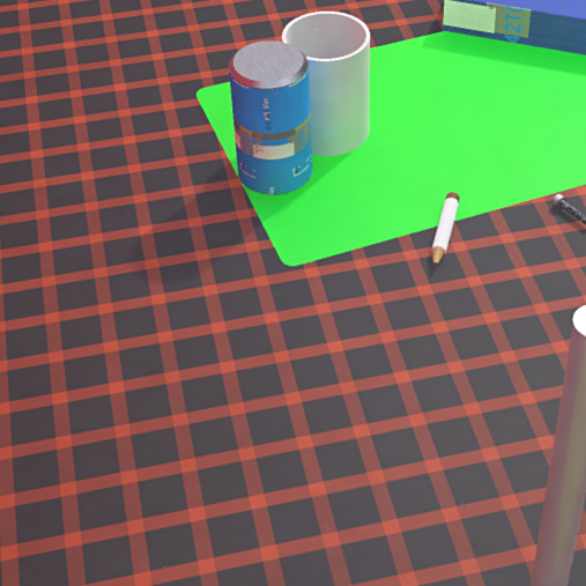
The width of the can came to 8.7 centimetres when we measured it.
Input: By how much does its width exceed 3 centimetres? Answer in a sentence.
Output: It works out to 5.7 centimetres.
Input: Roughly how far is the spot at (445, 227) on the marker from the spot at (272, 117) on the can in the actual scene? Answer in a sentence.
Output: It comes to 22.9 centimetres.
